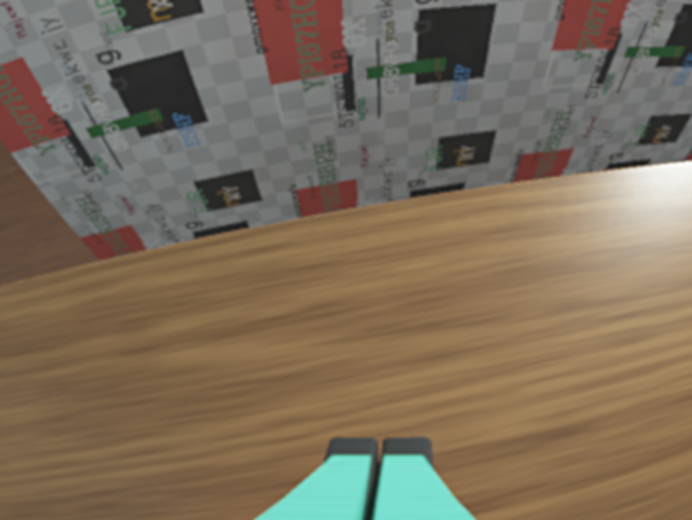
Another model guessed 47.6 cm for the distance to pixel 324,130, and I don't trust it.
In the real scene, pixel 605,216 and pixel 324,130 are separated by 27.5 cm, point to point.
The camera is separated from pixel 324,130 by 49.6 cm.
